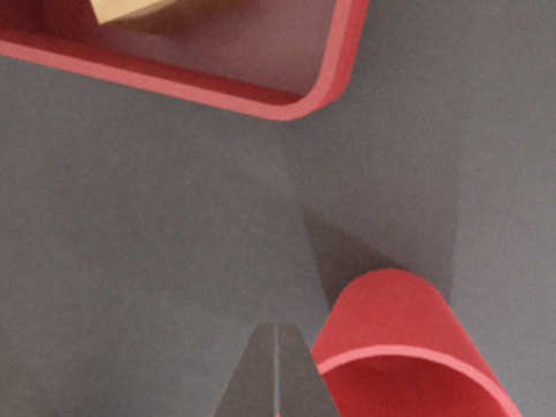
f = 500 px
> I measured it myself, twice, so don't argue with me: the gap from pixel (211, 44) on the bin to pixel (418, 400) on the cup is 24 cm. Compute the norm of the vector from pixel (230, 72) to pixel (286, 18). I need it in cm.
4.4
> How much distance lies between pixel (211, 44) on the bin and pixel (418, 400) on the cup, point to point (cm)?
24
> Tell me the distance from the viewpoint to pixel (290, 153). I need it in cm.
30.1
